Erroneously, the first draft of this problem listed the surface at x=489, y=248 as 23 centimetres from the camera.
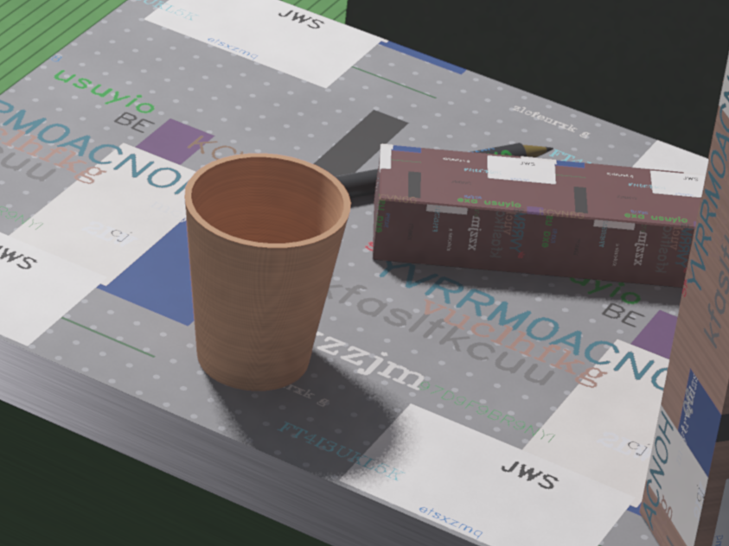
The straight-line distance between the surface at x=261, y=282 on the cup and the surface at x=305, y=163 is 7 centimetres.
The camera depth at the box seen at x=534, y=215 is 145 centimetres.
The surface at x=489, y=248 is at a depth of 146 centimetres.
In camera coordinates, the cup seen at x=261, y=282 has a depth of 132 centimetres.
